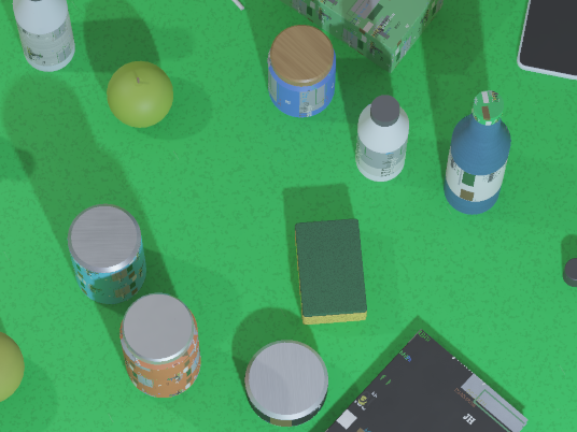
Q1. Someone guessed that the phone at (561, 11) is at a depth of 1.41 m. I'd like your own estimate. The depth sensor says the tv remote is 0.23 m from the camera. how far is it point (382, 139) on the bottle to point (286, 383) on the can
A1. 0.27 m

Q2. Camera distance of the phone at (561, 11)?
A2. 2.7 m

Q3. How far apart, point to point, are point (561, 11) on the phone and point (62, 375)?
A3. 0.67 m

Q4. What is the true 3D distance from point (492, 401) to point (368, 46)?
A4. 0.41 m

